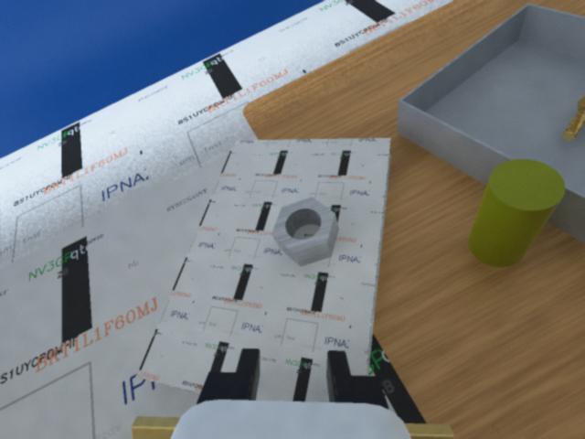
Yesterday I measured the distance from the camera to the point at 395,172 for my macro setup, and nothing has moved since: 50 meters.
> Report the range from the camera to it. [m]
Roughly 0.286 meters. The 50 meters figure must have the wrong number or unit.
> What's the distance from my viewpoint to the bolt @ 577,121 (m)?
0.254 meters
